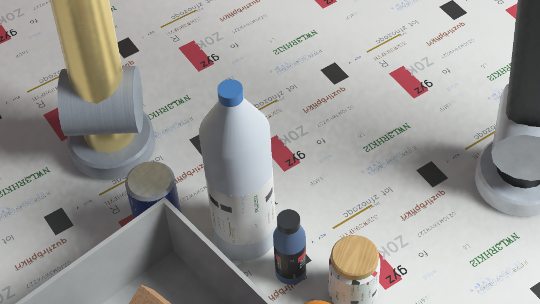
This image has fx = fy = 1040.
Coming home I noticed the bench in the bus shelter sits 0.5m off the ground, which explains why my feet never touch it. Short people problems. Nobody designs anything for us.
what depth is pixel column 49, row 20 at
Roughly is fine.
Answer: 1.7m
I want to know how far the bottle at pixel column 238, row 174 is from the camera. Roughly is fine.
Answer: 1.3m
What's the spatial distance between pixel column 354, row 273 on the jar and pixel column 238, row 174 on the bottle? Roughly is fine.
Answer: 0.2m
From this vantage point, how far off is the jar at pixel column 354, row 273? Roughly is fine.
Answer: 1.3m
